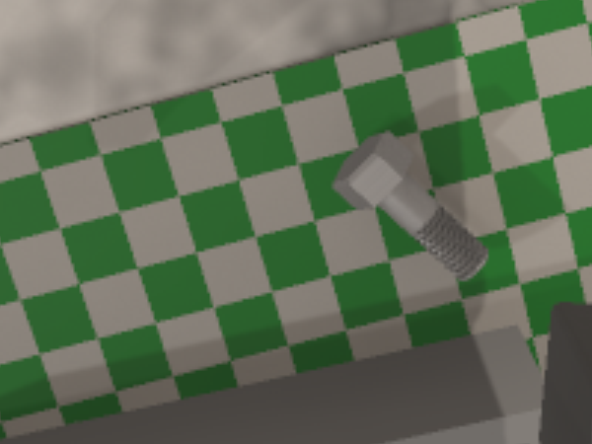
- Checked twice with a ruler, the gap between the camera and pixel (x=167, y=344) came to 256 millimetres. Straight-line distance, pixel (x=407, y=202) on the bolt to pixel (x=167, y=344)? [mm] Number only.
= 62
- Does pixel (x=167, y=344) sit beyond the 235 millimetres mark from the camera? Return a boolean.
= true
